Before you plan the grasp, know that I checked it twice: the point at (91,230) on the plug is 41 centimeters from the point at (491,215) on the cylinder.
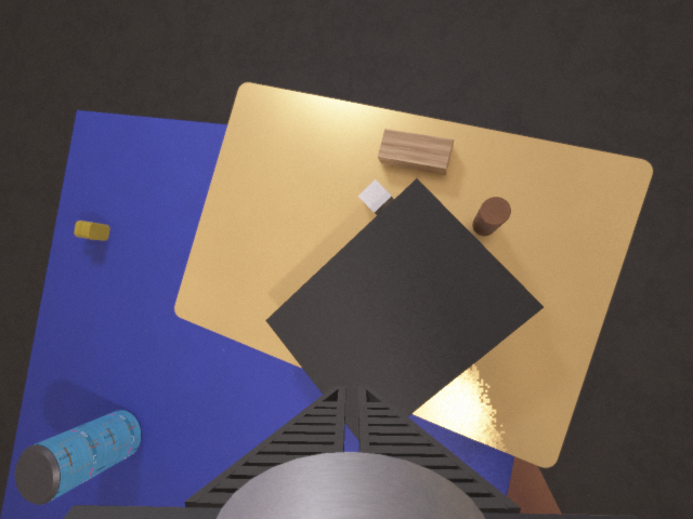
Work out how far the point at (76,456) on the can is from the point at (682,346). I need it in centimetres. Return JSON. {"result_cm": 113.1}
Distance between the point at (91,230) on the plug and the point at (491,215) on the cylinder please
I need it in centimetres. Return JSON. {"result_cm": 41}
